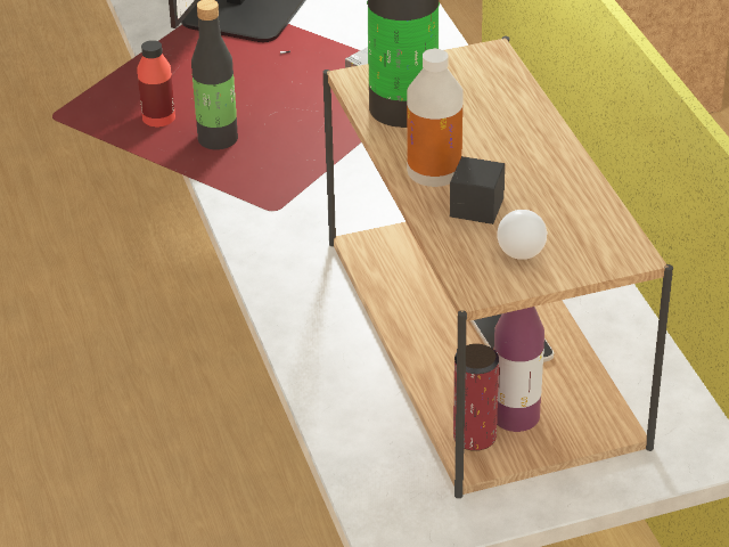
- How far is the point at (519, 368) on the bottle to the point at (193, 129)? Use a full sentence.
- In the real scene, the point at (519, 368) on the bottle and the point at (193, 129) are separated by 0.82 m, point to point.
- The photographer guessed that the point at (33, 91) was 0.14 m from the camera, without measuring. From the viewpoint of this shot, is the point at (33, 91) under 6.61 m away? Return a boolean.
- True
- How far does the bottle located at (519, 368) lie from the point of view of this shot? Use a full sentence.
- The camera is separated from the bottle located at (519, 368) by 2.29 m.
